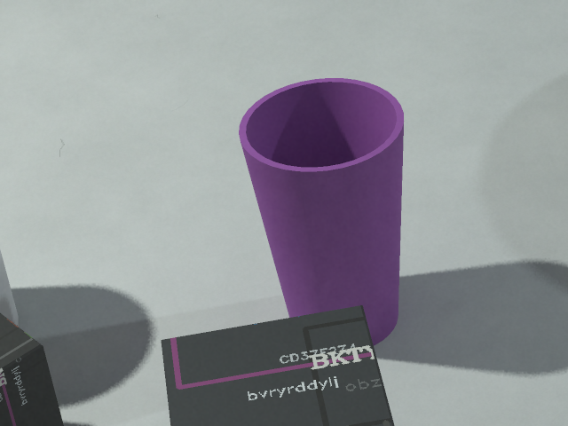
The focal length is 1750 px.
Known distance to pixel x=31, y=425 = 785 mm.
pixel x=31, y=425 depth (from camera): 785 mm
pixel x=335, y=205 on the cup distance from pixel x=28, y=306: 209 mm
